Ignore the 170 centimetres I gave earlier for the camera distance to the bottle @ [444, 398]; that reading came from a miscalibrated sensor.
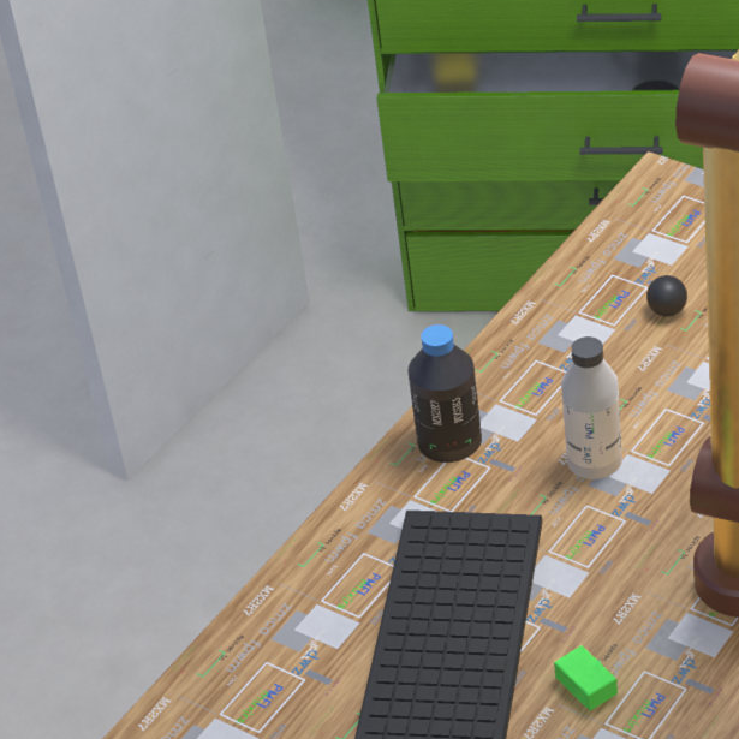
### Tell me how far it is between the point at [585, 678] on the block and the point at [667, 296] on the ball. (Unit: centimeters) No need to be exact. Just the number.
50

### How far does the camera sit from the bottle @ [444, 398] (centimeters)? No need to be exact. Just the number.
234

